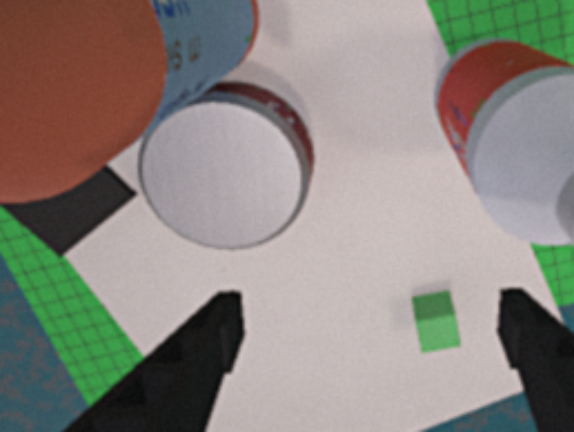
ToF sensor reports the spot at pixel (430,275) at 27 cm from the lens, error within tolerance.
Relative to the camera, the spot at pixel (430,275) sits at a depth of 27 cm.
